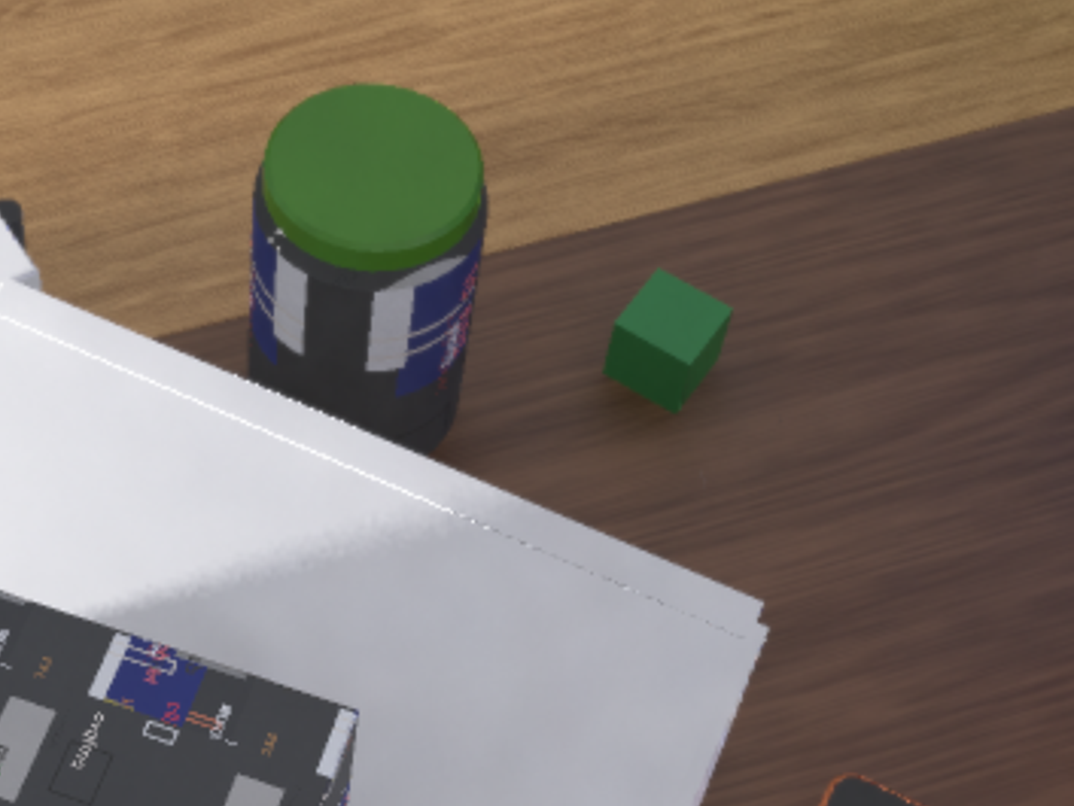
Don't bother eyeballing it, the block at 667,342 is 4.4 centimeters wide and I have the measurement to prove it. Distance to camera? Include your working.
Physical span ≈ 4.4 cm (as stated)
Edges: (622, 315), (709, 365)
Apparent span = √((709 − 622)² + (365 − 315)²) = 100 px
Focal length ≈ 2400 px
Depth = focal length × physical span / apparent span = 2400 × 4.4 / 100 = 105.6 cm
